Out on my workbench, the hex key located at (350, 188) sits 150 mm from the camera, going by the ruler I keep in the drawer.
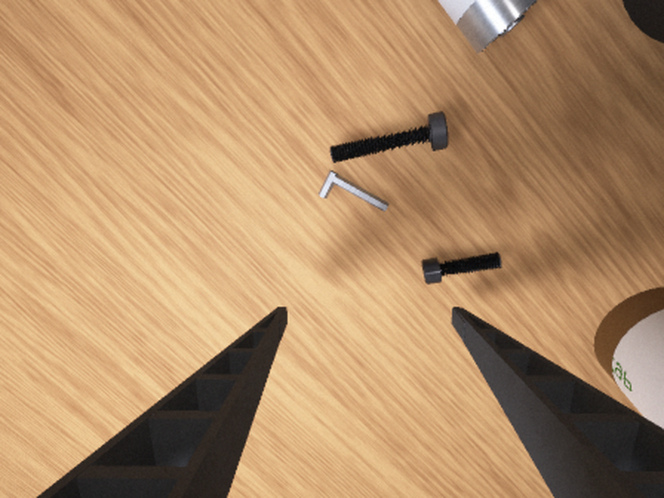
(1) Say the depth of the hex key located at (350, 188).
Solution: 150 mm
